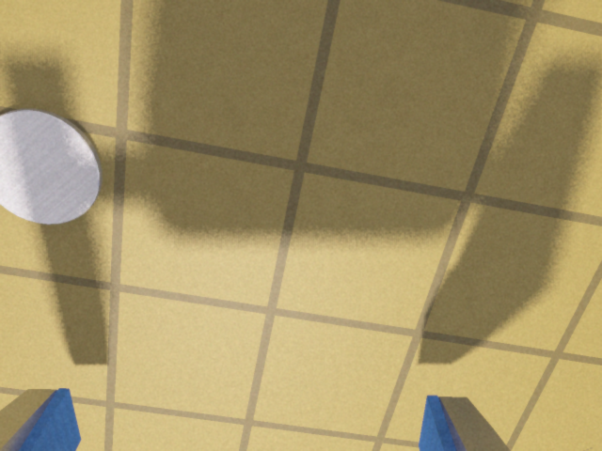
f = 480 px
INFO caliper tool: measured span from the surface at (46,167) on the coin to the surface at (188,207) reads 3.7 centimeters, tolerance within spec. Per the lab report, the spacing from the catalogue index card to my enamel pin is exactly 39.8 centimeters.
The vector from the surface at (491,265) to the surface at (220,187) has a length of 8.1 centimeters.
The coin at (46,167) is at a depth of 12.4 centimeters.
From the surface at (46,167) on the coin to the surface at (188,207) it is 3.7 centimeters.
